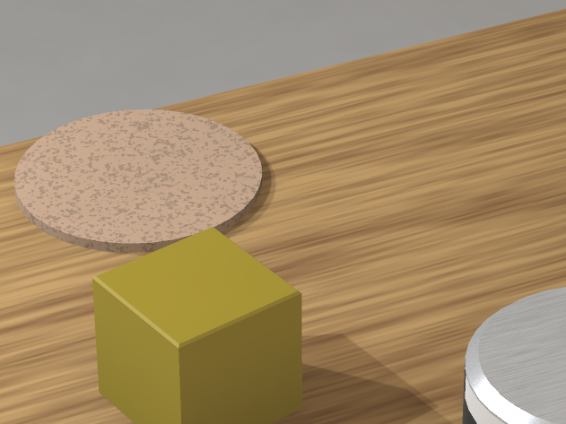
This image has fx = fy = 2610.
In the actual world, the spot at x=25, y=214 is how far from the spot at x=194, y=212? 6.2 cm.
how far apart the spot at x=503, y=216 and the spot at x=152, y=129 14.2 cm.
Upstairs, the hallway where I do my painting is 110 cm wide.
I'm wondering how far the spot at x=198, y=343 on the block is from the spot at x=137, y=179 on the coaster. 16.7 cm.
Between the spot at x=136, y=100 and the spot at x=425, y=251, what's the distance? 162.8 cm.
